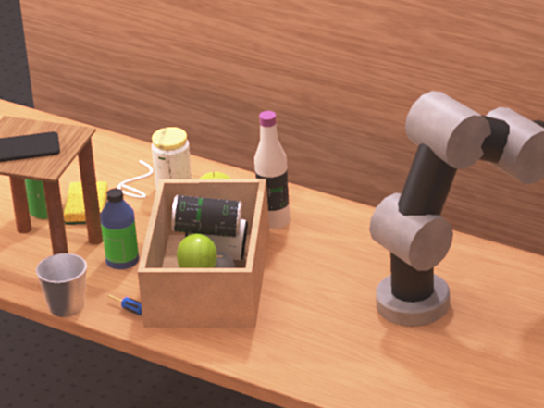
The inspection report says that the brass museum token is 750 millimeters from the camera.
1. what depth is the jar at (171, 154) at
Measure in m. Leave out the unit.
4.15
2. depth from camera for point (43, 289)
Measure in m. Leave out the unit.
3.88
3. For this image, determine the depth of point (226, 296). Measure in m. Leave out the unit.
3.81
